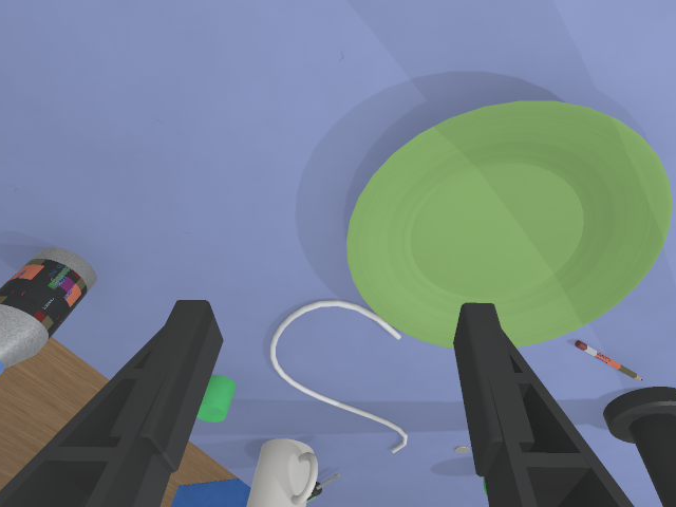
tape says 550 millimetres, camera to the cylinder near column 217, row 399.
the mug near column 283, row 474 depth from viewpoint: 636 millimetres
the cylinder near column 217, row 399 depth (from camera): 550 millimetres
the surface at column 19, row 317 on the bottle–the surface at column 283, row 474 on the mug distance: 428 millimetres
